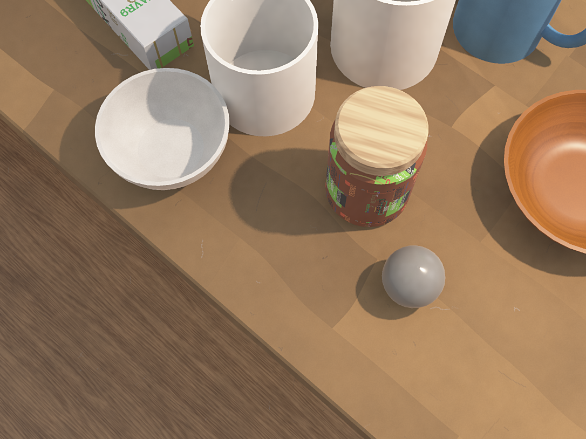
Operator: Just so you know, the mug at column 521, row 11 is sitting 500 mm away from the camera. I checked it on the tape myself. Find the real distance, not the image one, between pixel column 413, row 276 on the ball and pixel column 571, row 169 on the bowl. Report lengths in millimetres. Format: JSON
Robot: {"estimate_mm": 166}
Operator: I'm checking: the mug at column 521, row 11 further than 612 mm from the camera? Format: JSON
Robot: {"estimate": false}
